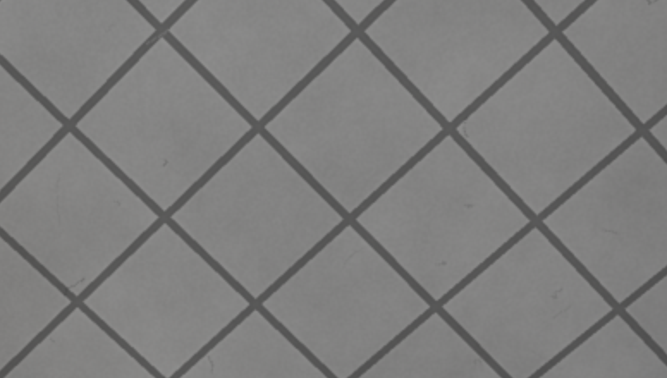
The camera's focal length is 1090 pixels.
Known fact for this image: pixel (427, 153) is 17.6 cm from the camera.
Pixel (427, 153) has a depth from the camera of 17.6 cm.
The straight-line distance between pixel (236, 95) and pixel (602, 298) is 6.9 cm.
